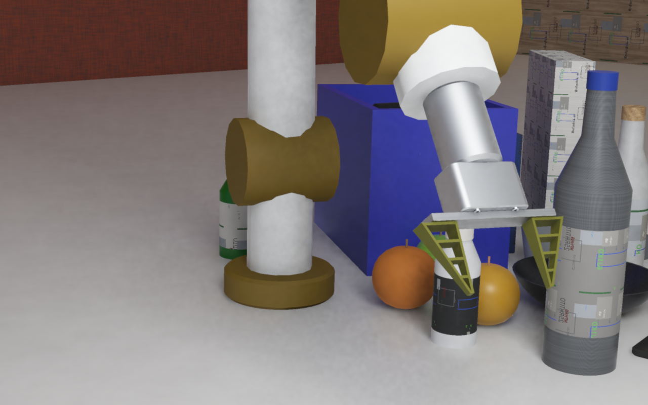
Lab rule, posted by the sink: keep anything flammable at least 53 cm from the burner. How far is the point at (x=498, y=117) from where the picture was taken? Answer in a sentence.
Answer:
Along the camera's viewing axis, the point at (x=498, y=117) is 134.3 cm out.
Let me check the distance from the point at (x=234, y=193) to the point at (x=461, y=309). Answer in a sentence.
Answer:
The Euclidean distance from the point at (x=234, y=193) to the point at (x=461, y=309) measures 31.4 cm.
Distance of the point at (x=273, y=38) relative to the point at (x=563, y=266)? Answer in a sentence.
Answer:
The point at (x=563, y=266) and the point at (x=273, y=38) are 41.5 cm apart.
